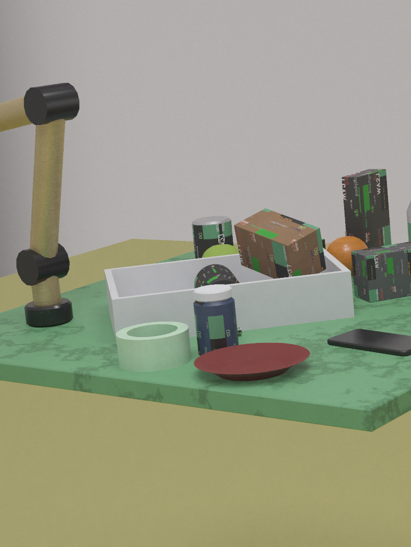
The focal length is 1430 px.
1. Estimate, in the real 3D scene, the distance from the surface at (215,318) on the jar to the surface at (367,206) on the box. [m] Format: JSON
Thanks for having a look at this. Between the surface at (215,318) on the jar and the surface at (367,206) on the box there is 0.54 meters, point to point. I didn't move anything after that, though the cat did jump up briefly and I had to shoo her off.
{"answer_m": 0.54}
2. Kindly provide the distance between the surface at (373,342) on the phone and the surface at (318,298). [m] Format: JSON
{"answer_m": 0.17}
